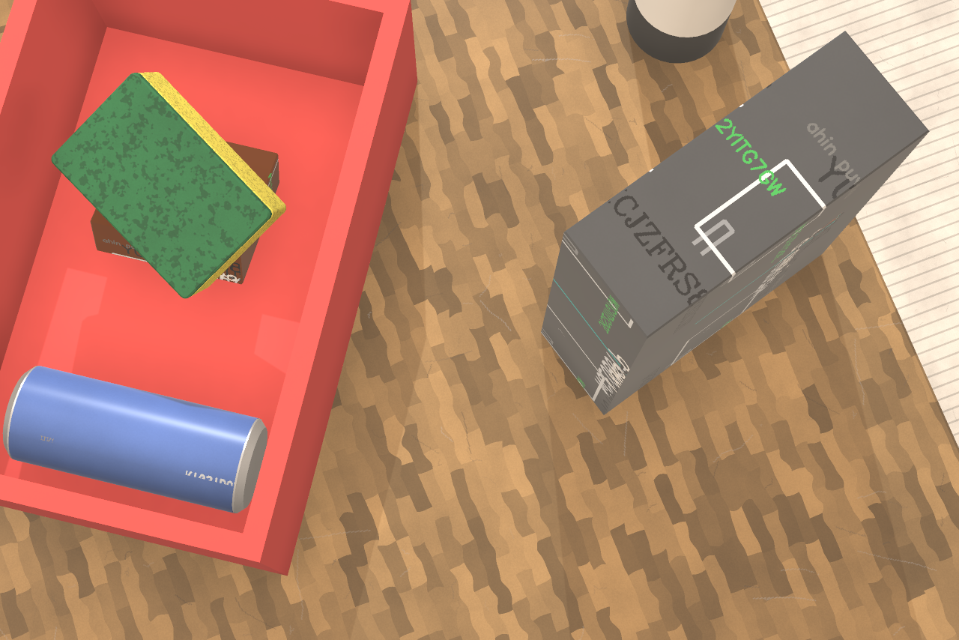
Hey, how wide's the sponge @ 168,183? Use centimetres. 7.3 centimetres
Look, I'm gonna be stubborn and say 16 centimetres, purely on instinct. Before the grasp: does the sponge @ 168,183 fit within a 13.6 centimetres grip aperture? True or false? True
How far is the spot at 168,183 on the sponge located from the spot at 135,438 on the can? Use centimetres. 13.7 centimetres
